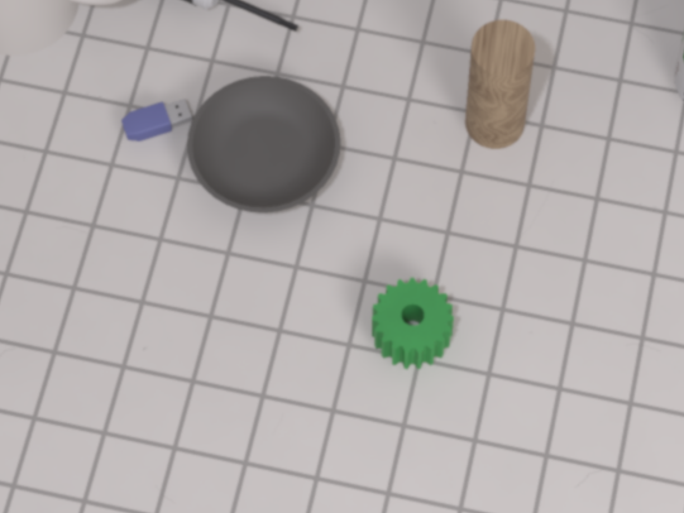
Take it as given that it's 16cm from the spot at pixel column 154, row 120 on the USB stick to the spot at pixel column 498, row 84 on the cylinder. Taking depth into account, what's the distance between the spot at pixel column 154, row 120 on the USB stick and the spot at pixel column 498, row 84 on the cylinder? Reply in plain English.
Measured in 3D, the distance from the spot at pixel column 154, row 120 on the USB stick to the spot at pixel column 498, row 84 on the cylinder is 16cm.
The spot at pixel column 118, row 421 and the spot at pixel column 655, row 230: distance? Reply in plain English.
A string stretched from the spot at pixel column 118, row 421 to the spot at pixel column 655, row 230 would measure 24.9cm.
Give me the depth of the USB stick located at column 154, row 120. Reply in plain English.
The range from the camera to the USB stick located at column 154, row 120 is 99.1cm.
